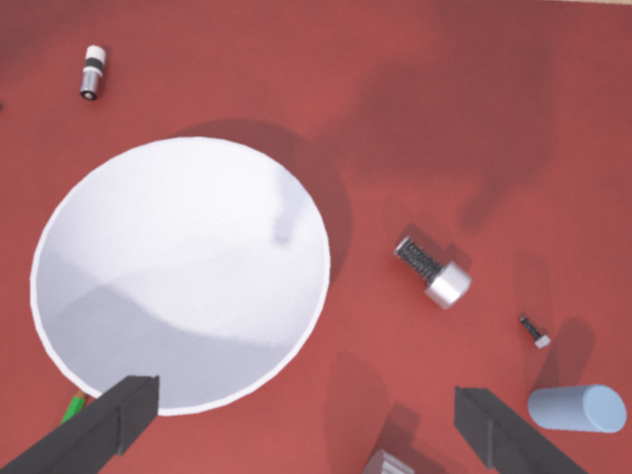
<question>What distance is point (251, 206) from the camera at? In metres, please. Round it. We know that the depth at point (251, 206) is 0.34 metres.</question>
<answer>0.34</answer>
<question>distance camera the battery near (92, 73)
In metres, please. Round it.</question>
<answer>0.39</answer>
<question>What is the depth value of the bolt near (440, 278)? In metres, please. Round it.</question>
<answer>0.32</answer>
